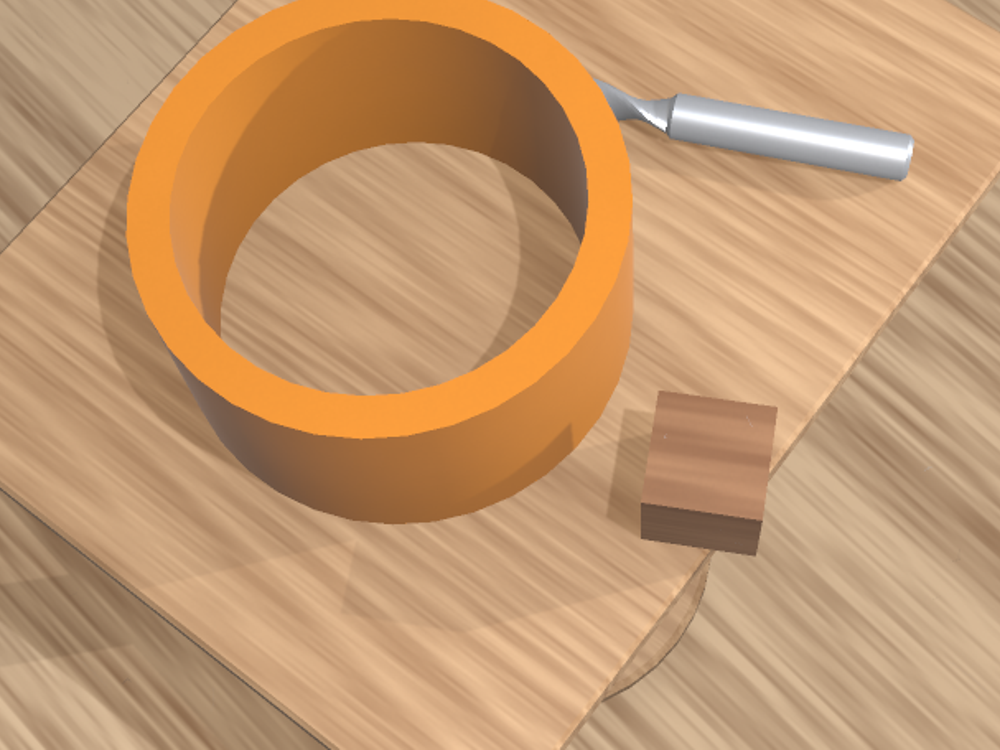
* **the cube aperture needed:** 2 centimetres.
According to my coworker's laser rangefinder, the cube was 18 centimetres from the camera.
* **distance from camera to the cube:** 18 centimetres.
